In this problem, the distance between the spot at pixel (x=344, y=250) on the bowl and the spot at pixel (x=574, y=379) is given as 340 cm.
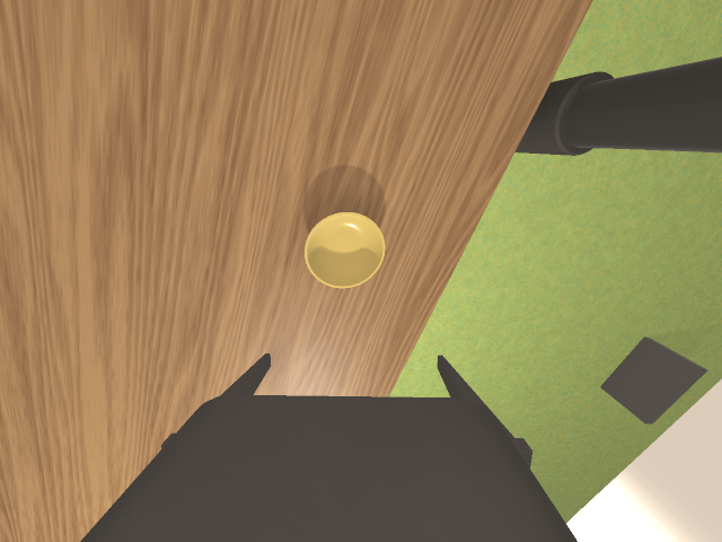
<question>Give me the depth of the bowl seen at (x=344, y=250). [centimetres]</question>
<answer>The depth is 44.5 cm.</answer>
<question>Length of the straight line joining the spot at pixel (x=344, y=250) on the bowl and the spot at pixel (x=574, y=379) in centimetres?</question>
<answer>It comes to 340 cm.</answer>
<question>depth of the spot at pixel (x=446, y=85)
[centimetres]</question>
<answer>That's 37.7 cm.</answer>
